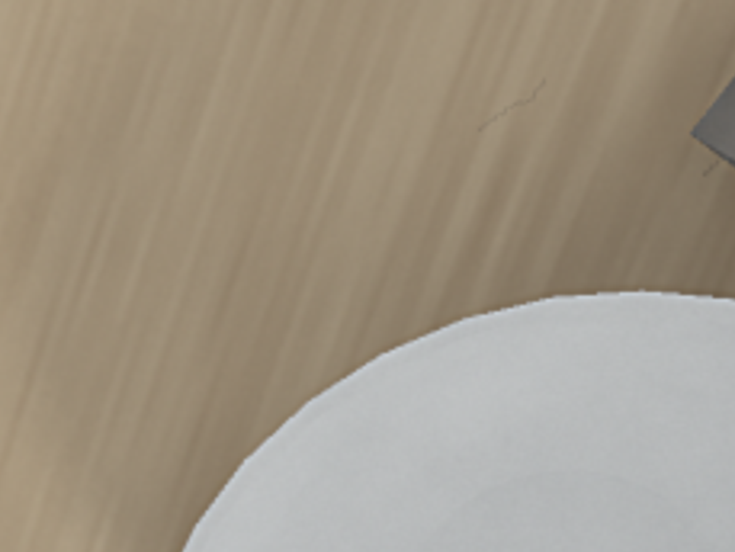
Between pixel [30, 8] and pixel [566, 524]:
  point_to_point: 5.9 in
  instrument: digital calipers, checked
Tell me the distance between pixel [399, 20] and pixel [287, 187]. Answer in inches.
About 1.6 in.

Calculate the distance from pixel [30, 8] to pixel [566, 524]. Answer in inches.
5.9 in.

